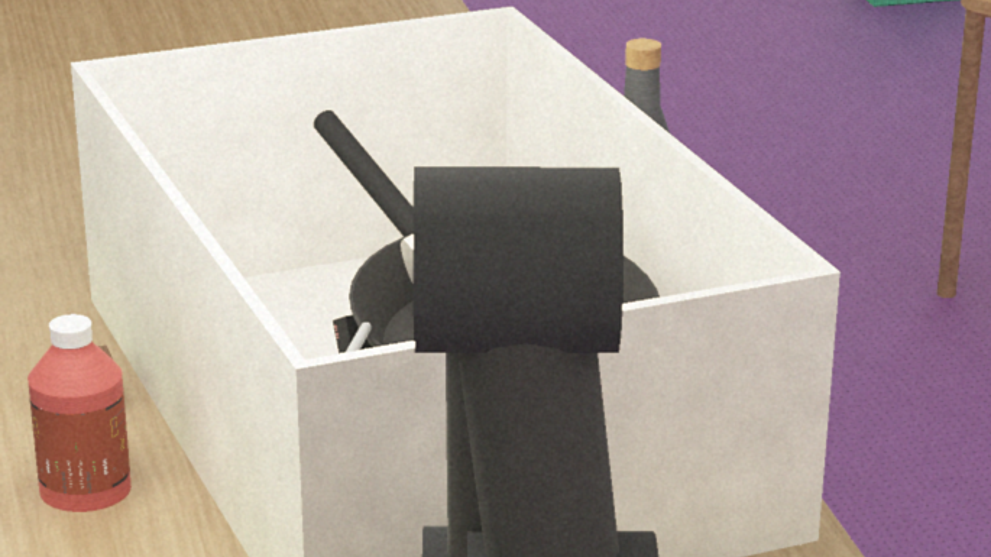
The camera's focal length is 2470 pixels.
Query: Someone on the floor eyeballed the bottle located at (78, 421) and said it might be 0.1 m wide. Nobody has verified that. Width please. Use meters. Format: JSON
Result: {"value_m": 0.07}
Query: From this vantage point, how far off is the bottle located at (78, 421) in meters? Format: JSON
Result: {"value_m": 1.83}
